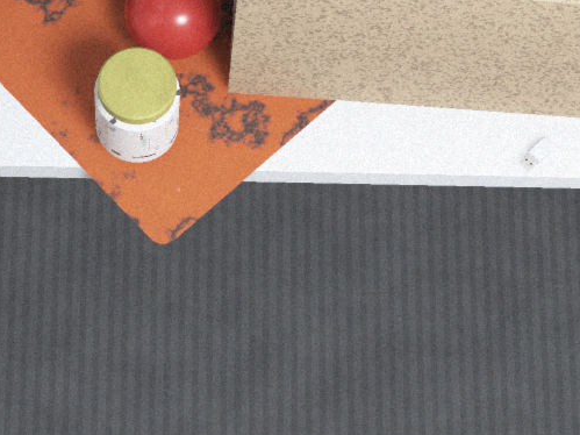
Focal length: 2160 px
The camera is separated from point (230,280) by 2.49 metres.
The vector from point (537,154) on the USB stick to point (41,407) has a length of 0.79 metres.
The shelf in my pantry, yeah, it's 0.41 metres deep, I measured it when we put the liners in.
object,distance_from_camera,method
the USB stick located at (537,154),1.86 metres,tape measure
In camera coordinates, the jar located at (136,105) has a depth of 1.76 metres.
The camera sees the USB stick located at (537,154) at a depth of 1.86 metres.
